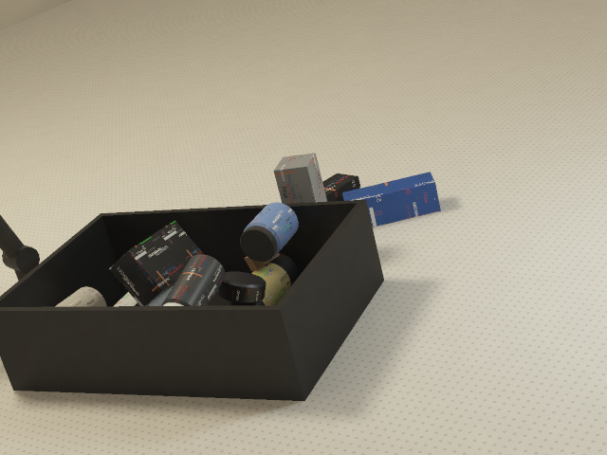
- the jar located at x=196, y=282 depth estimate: 1.85 metres.
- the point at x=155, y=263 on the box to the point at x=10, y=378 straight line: 0.35 metres.
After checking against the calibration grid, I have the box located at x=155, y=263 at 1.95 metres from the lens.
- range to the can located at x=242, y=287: 1.91 metres.
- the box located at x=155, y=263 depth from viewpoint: 1.95 metres.
